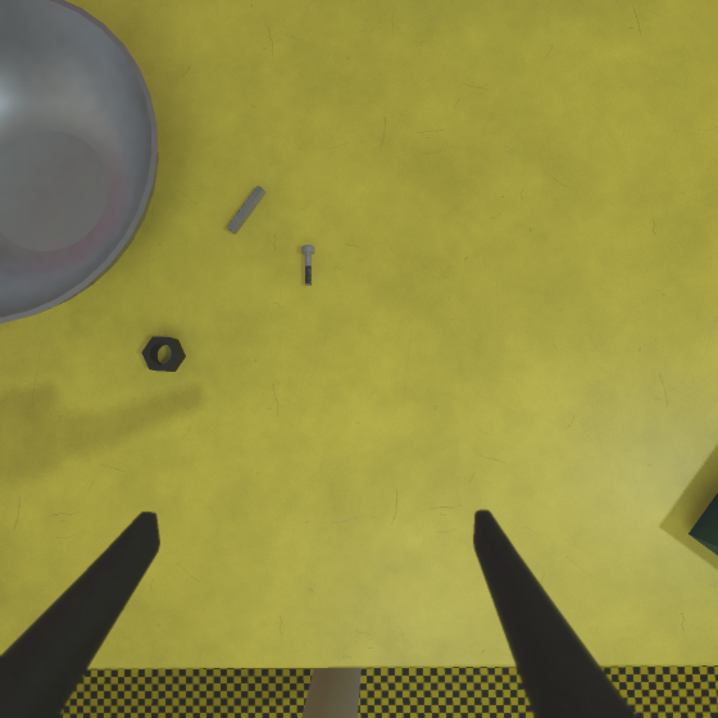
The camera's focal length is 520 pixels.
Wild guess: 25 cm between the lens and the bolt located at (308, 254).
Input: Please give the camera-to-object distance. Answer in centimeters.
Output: 30.3 cm
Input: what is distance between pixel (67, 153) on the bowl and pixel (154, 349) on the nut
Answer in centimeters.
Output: 13.2 cm
